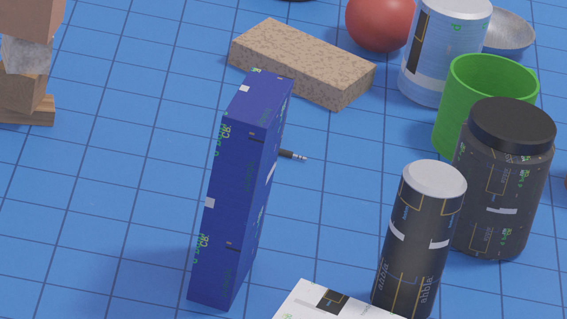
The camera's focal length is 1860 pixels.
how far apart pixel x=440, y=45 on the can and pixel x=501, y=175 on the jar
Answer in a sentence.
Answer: The segment joining pixel x=440, y=45 on the can and pixel x=501, y=175 on the jar has a length of 0.26 m.
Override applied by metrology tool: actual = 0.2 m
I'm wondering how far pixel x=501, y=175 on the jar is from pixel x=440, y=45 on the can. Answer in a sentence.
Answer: The distance from pixel x=440, y=45 on the can to pixel x=501, y=175 on the jar is 0.2 m.
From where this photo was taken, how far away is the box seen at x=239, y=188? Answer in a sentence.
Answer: Along the camera's viewing axis, the box seen at x=239, y=188 is 1.11 m out.
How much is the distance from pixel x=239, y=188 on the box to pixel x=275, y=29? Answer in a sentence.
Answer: A straight line from pixel x=239, y=188 on the box to pixel x=275, y=29 would be 0.35 m long.
